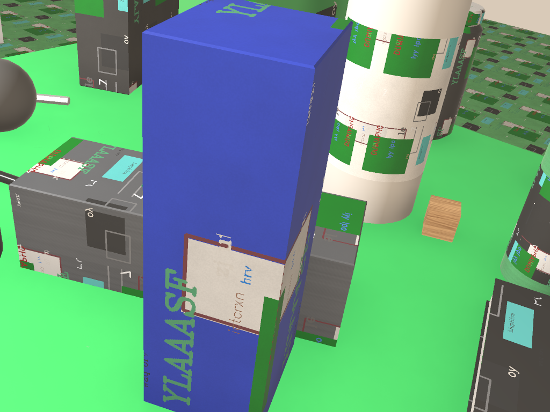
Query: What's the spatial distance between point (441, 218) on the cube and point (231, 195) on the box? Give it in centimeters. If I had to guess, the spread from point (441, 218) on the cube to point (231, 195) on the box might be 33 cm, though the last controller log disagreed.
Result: 28 cm.
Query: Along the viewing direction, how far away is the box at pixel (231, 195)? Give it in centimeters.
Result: 23 cm.
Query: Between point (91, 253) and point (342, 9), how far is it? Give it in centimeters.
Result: 30 cm.
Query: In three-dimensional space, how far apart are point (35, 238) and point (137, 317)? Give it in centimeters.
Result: 8 cm.
